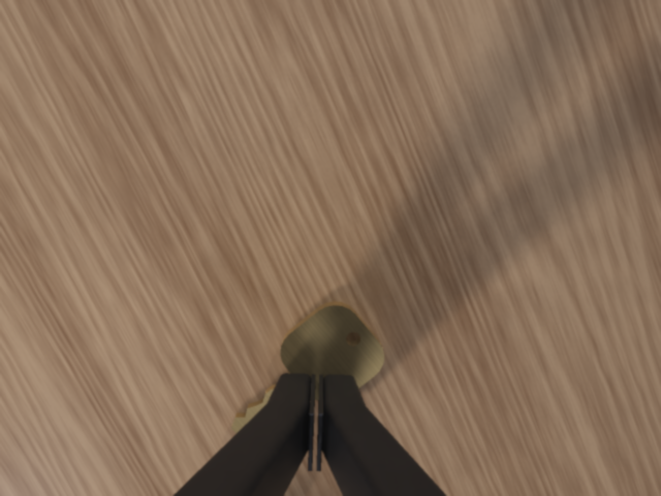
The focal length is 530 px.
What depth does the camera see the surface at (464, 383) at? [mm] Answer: 153 millimeters.
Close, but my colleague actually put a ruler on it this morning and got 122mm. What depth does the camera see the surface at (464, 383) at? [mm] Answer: 122 millimeters.
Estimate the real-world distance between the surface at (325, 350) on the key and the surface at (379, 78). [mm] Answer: 59 millimeters.
